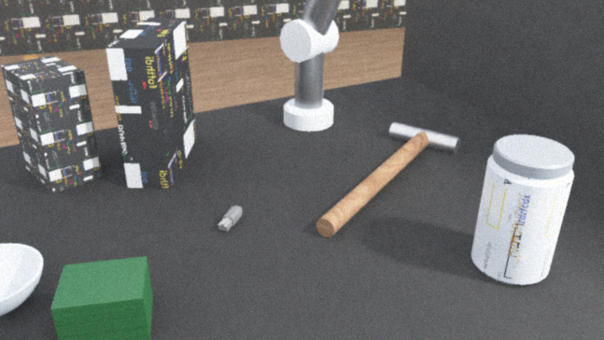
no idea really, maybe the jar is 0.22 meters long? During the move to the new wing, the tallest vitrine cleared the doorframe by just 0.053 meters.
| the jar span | 0.15 meters |
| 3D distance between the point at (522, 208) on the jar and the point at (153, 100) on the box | 0.45 meters |
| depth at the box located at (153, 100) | 0.7 meters |
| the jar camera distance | 0.54 meters |
